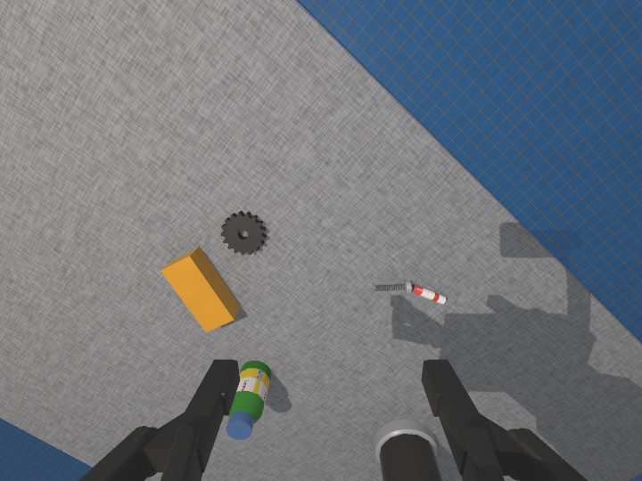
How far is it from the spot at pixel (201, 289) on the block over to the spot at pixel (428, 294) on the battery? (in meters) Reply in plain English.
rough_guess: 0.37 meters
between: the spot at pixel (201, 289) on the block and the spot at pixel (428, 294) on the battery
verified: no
Around 0.273 meters, point to point.

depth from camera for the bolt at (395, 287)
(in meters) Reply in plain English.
Its depth is about 0.402 meters.

